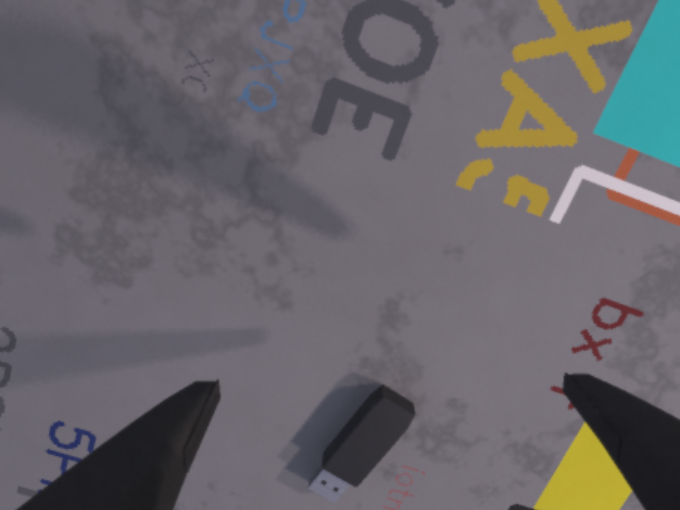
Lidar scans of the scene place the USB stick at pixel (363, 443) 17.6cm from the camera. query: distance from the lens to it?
17.6cm
